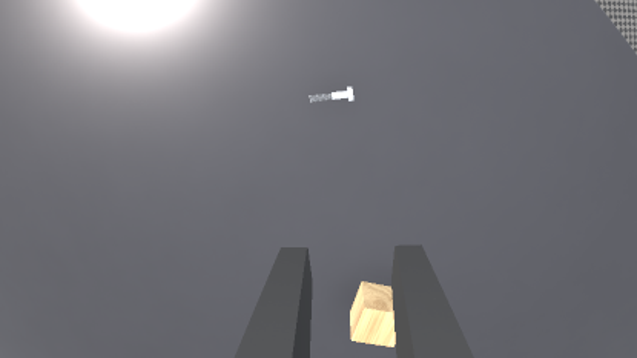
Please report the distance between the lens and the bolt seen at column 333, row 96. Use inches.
Around 11.6 inches

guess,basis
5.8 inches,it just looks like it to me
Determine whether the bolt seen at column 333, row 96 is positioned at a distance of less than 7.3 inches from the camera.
Nope

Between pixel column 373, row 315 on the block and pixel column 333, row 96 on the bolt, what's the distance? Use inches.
Around 7.6 inches

